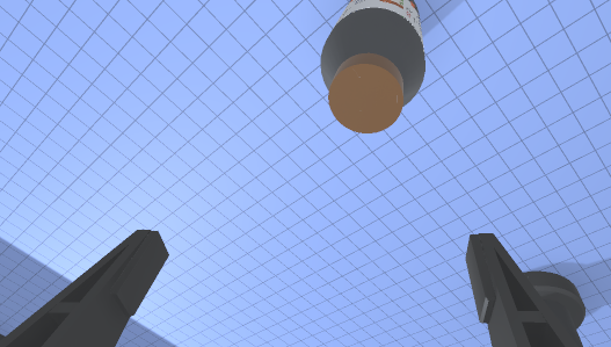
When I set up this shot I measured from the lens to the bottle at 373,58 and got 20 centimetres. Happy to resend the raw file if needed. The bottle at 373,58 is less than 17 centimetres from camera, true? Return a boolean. False
